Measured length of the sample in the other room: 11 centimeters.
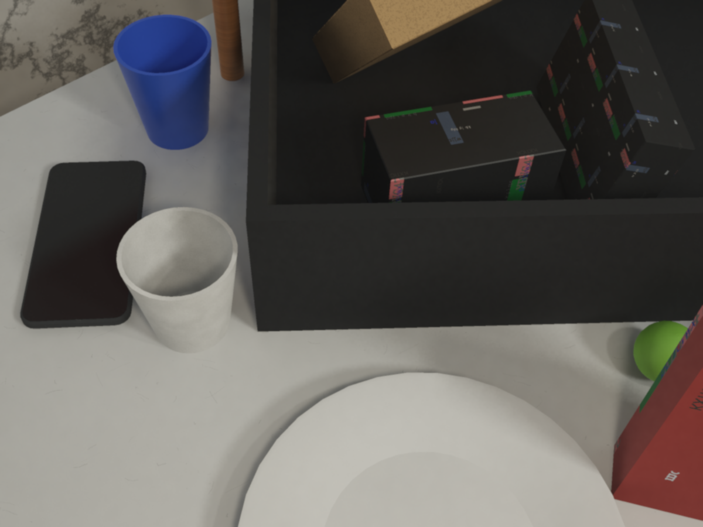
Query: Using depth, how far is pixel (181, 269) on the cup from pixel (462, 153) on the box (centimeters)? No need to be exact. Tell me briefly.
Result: The distance is about 22 centimeters.
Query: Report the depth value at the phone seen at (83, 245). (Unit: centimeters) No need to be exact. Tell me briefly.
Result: About 62 centimeters from the camera.
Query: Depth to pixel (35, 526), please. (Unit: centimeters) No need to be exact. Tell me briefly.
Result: It's about 50 centimeters away.
